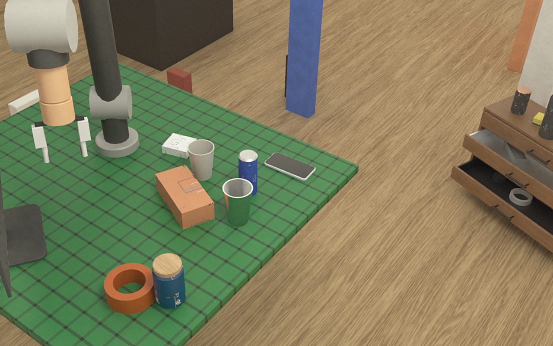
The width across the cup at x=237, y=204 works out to 7 centimeters.
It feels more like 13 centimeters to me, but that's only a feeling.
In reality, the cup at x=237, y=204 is 7 centimeters wide.
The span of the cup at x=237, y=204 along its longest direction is 13 centimeters.
